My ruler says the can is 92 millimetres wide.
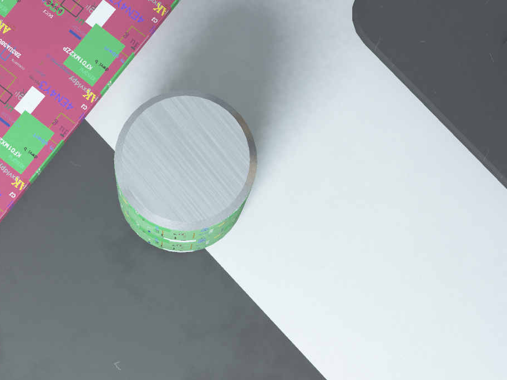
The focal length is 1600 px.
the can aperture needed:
92 millimetres.
